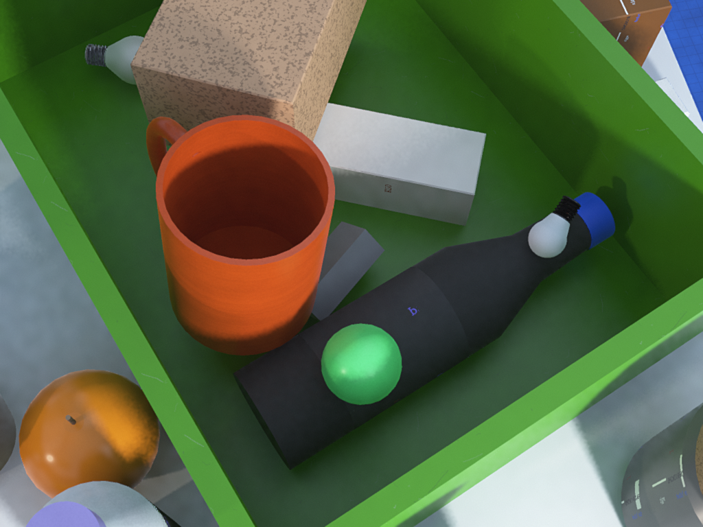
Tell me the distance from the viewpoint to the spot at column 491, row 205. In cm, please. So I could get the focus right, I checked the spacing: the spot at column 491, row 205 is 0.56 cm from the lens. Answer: 0.56 cm can't be right. It looks like about 56.5 cm.
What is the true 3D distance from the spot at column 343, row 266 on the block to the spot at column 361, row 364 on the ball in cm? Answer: Roughly 9.9 cm.
